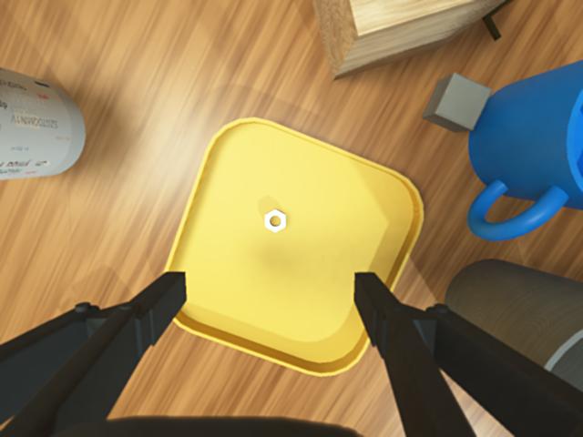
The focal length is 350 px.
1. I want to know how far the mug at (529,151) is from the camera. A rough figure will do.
approx. 7 inches
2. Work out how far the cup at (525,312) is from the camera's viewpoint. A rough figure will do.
approx. 7 inches
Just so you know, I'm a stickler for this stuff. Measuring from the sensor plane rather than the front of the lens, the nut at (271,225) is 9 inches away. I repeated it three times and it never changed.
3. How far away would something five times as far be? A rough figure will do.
45 inches
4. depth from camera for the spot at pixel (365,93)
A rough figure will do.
approx. 9 inches
